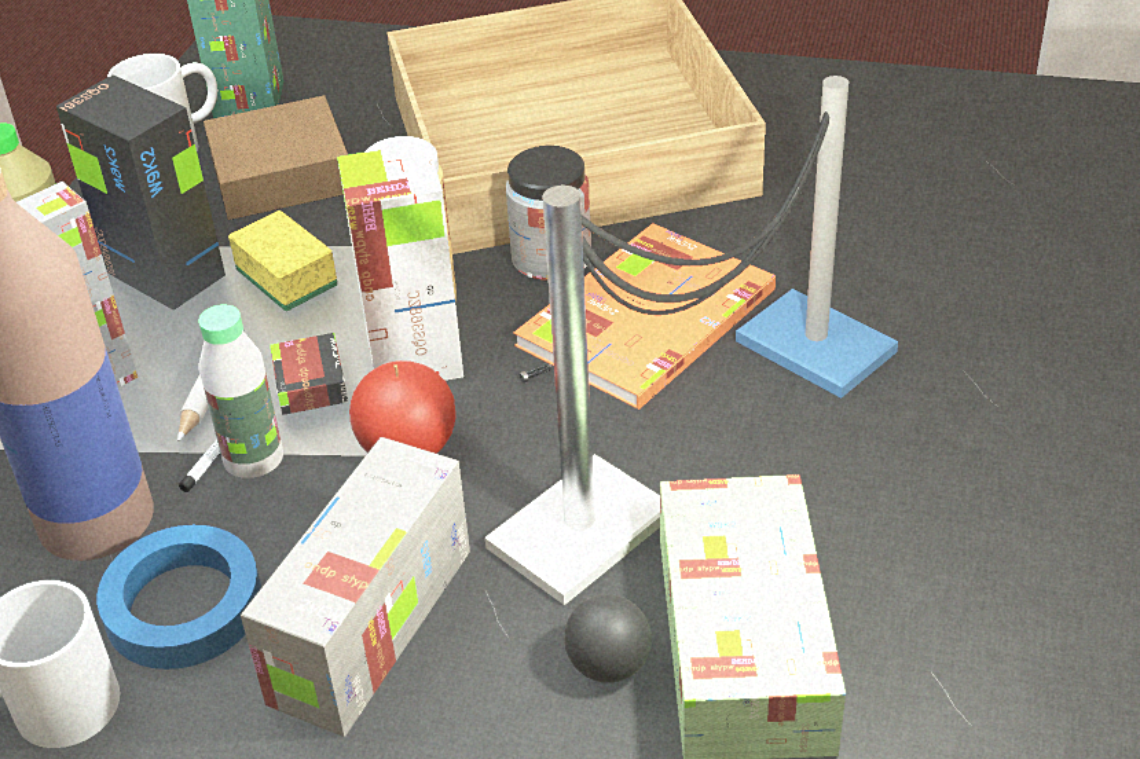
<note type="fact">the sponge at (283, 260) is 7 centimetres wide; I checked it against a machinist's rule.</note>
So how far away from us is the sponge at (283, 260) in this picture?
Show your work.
Physical size: about 7.0 cm (from the question)
Edge pixels: (259, 287), (307, 231)
Size in the image = sqrt((307 - 259)^2 + (287 - 231)^2) = 74 px
Focal length: about 1540 px
Depth = focal length * physical size / size in the image = 1540 * 7.0 / 74 = 145.7 cm
